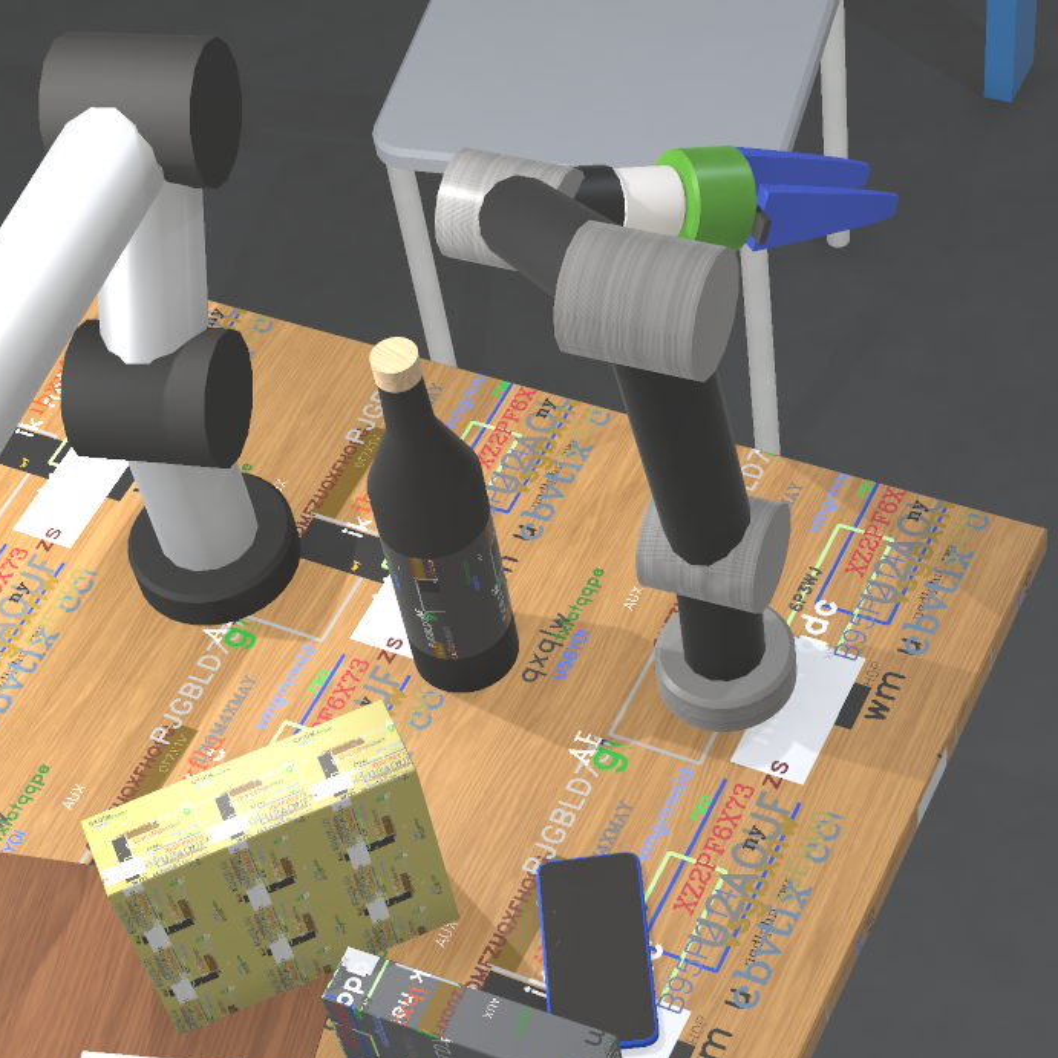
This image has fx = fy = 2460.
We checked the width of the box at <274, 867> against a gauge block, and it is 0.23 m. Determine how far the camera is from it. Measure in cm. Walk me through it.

Actual size = 23.0 cm (from the question)
Edges: (126, 929), (427, 807)
Size in pixels = sqrt((427 - 126)^2 + (929 - 807)^2) = 325 px
Depth = focal length * actual size / size in pixels = 2460 * 23.0 / 325 = 174.1 cm
